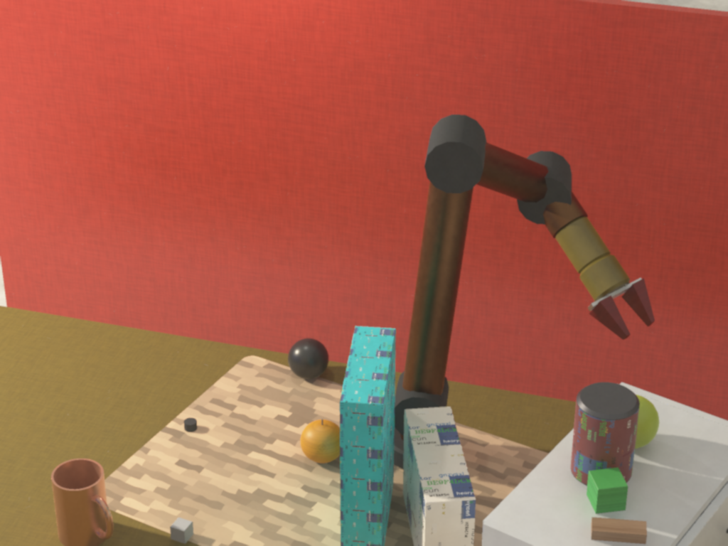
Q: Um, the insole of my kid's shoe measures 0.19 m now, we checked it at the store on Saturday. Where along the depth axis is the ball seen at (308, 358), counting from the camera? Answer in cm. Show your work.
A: Actual size ≈ 6.4 cm
Endpoints: (288, 358), (328, 358)
Size in the image = 328 - 288 = 40 px
Focal length ≈ 1620 px
Distance from the camera = focal length × actual size / size in the image = 1620 × 6.4 / 40 = 259.2 cm
